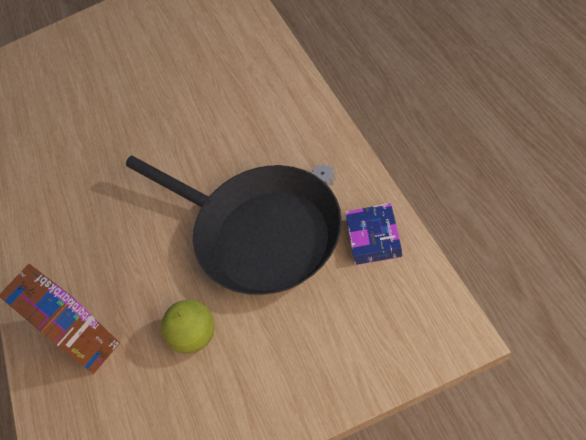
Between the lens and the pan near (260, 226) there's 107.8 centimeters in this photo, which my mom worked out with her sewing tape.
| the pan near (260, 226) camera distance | 107.8 centimeters |
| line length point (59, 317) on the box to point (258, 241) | 33.7 centimeters |
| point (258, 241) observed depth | 106.3 centimeters |
